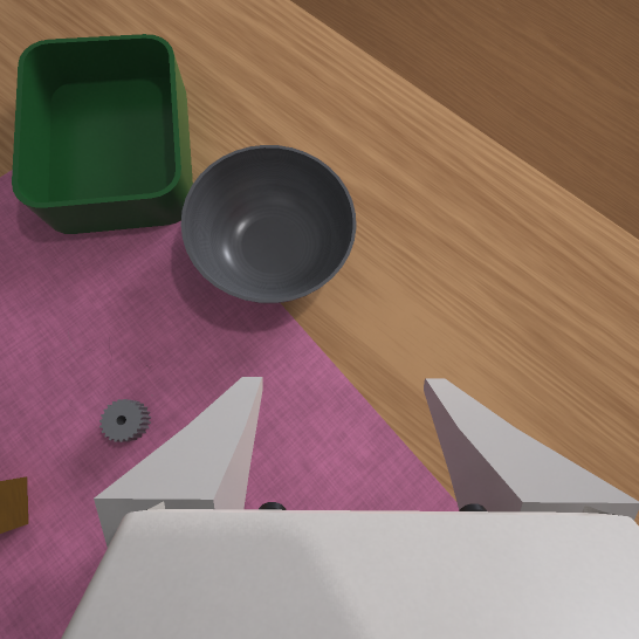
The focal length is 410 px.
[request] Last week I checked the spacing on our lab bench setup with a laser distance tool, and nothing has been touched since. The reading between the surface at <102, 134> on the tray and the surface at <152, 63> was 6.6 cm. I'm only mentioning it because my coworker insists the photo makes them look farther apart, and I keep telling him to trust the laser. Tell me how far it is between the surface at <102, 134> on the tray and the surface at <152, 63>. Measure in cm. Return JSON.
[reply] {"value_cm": 6.6}
